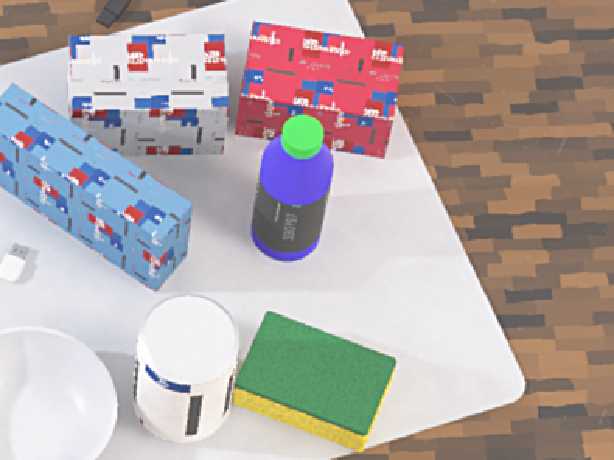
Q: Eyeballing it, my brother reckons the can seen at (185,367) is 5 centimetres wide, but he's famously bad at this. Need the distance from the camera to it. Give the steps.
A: Actual span ≈ 7.3 cm
Edge pixels: (135, 362), (234, 373)
Apparent span = √((234 − 135)² + (373 − 362)²) = 100 px
Focal length ≈ 3090 px
Distance from the camera = focal length × actual span ÷ apparent span = 3090 × 7.3 ÷ 100 = 225.6 cm
